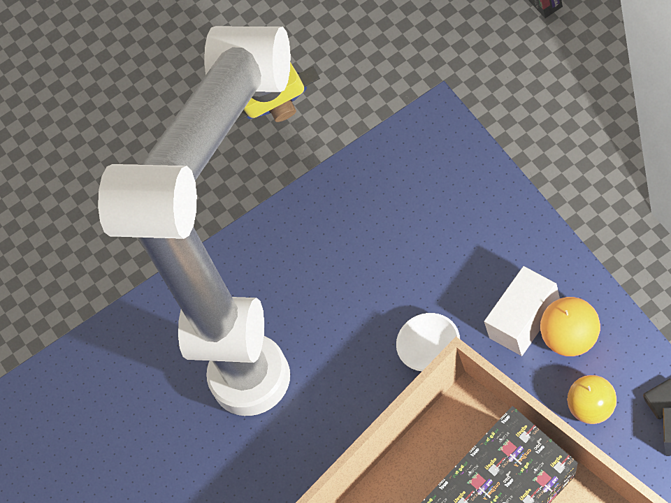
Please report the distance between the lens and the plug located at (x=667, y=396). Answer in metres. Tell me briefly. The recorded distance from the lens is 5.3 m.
5.3 m from the camera.
